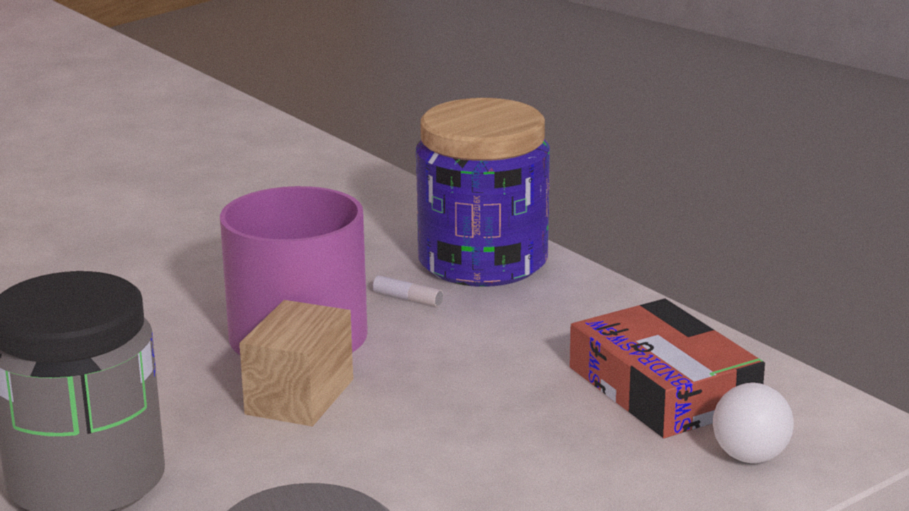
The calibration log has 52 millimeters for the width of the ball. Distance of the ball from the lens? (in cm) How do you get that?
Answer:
True span ≈ 5.2 cm (your figure)
Endpoints: (725, 394), (781, 451)
Span in pixels = √((781 - 725)² + (451 - 394)²) = 80 px
Focal length ≈ 1670 px
Depth = focal length · true span / span in pixels = 1670 · 5.2 / 80 = 108.5 cm
